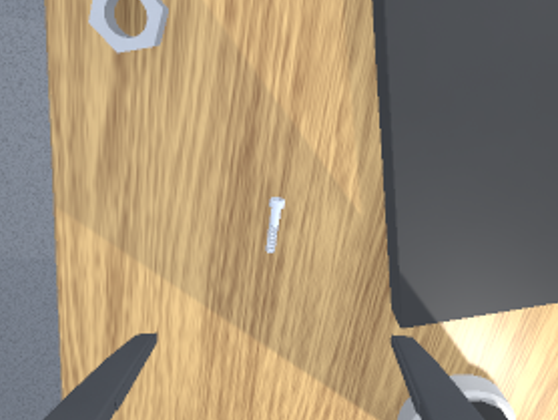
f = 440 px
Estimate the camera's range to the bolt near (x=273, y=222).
Around 27.4 centimeters.
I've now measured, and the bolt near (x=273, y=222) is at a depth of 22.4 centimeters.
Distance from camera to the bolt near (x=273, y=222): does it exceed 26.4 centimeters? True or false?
False.
